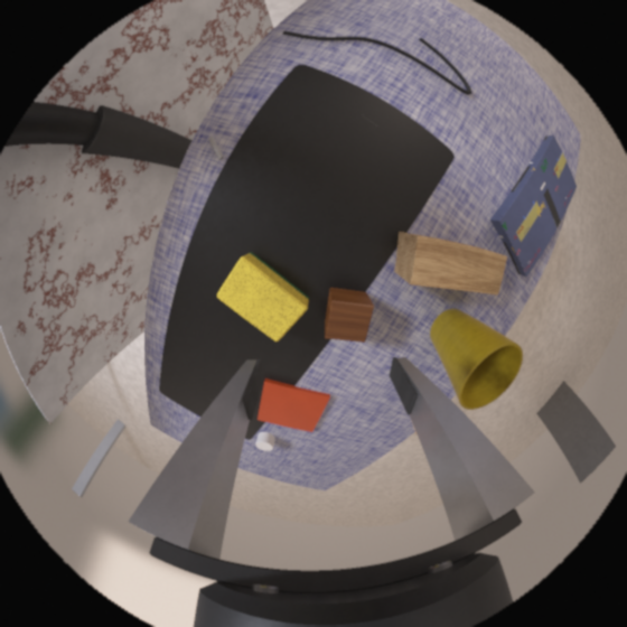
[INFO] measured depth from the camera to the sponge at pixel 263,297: 220 millimetres
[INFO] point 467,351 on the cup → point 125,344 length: 887 millimetres
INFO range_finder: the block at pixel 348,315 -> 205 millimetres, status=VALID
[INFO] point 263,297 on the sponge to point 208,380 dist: 192 millimetres
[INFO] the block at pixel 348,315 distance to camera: 205 millimetres
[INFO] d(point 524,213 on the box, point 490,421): 2131 millimetres
